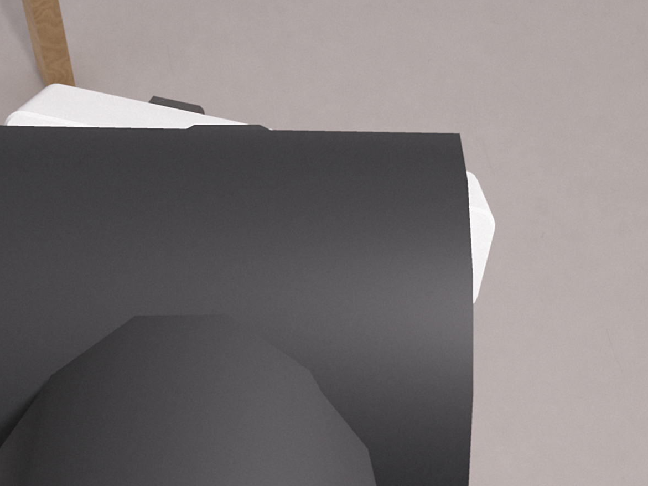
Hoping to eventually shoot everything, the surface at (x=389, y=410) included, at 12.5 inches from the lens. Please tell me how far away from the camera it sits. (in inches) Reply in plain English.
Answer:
The camera is 10.2 inches from the surface at (x=389, y=410).
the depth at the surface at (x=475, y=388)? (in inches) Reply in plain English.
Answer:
The surface at (x=475, y=388) sits about 76 inches away.
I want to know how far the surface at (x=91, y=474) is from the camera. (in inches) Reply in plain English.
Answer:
Roughly 9.1 inches from the viewpoint.
